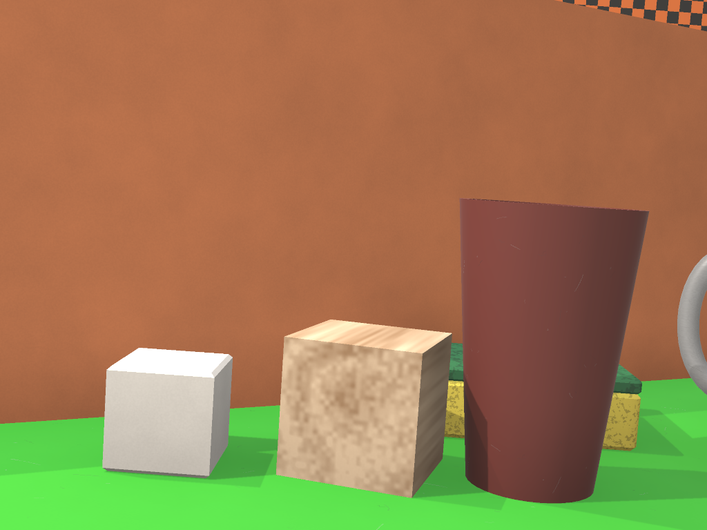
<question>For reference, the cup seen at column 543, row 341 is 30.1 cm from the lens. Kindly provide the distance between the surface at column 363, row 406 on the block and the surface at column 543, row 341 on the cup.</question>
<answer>about 6.5 cm</answer>
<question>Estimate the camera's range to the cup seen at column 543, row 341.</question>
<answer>30.1 cm</answer>
